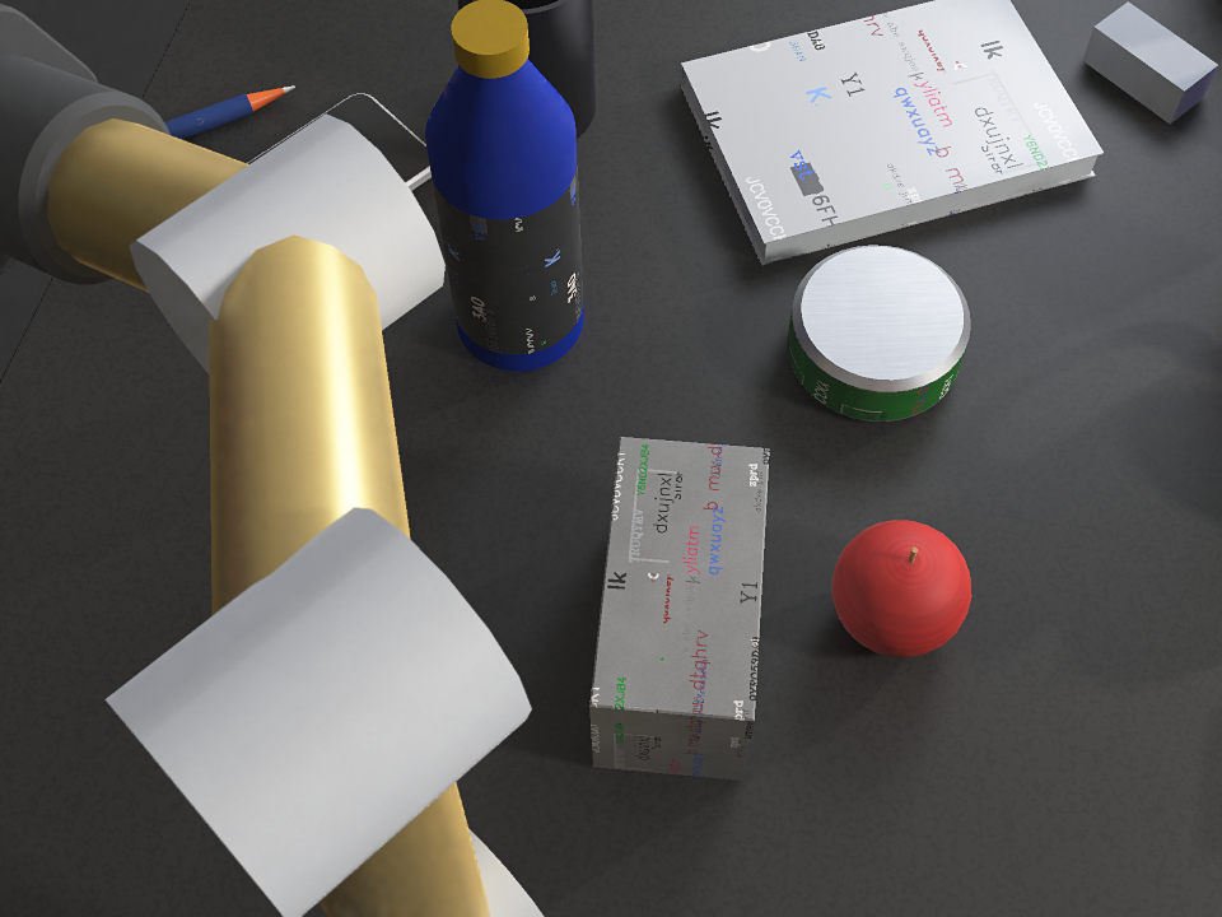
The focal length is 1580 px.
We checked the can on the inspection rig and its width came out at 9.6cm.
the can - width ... 9.6cm
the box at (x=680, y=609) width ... 7.3cm
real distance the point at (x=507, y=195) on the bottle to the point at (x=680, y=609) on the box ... 21.7cm
